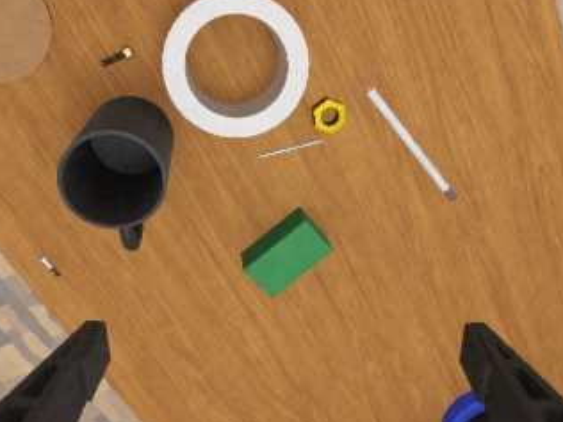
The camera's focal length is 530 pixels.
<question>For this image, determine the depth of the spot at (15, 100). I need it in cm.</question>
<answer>~41 cm</answer>
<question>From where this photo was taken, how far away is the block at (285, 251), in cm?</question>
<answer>~46 cm</answer>
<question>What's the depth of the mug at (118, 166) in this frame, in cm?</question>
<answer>~44 cm</answer>
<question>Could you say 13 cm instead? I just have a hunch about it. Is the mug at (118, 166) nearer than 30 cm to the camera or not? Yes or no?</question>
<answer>no</answer>
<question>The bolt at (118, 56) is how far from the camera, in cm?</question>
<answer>~40 cm</answer>
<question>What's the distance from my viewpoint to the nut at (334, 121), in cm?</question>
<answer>~45 cm</answer>
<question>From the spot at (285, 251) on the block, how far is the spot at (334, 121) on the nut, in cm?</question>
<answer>~12 cm</answer>
